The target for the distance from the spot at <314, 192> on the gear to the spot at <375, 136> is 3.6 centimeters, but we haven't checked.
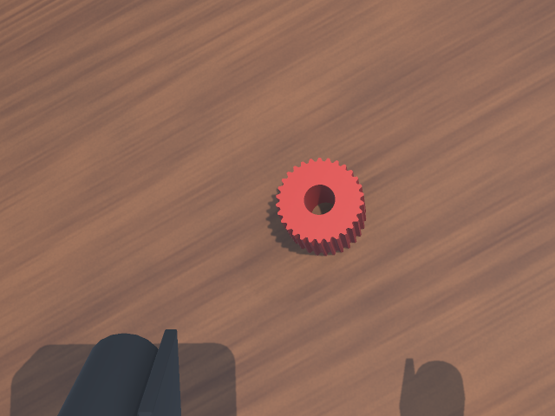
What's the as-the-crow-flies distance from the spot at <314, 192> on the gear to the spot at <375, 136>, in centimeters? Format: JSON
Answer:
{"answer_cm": 3.2}
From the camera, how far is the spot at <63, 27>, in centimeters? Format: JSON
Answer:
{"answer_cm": 25.7}
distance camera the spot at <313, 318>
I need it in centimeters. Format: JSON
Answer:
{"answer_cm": 21.6}
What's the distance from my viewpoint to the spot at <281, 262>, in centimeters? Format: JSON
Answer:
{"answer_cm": 22.2}
